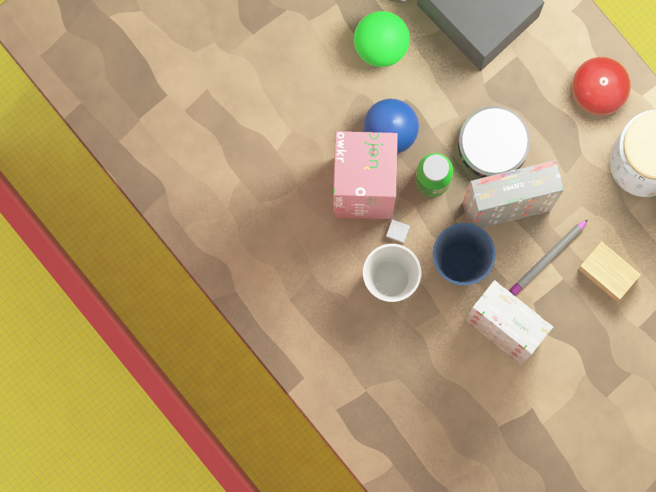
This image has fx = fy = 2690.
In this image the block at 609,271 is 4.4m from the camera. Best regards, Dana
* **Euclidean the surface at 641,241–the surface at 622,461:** 0.37m
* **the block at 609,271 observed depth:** 4.4m
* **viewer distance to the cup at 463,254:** 4.45m
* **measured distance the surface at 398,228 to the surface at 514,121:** 0.26m
